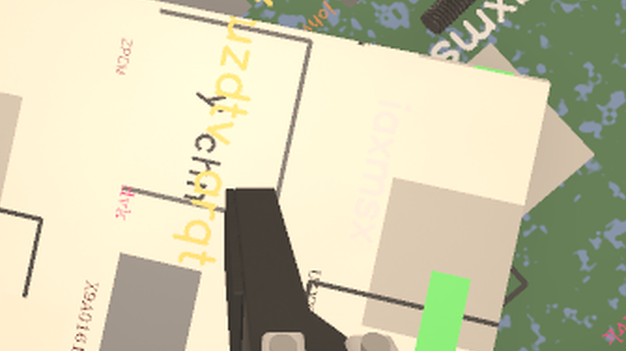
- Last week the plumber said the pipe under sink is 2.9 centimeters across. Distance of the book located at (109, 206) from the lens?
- 16.5 centimeters
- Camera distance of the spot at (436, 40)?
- 18.2 centimeters
